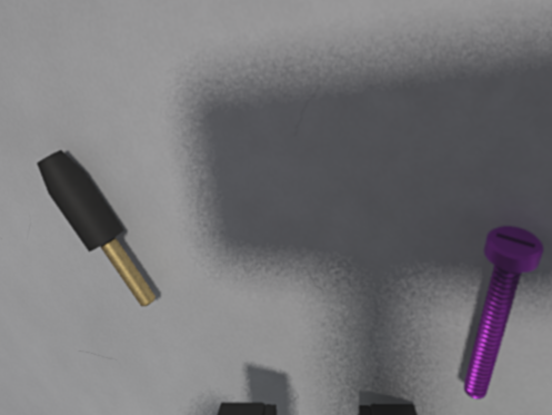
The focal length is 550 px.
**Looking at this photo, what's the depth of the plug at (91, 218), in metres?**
Roughly 0.125 m.

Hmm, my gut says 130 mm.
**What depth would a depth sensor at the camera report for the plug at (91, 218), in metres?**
About 0.125 m.

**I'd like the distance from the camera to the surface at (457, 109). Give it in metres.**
Depth: 0.073 m.

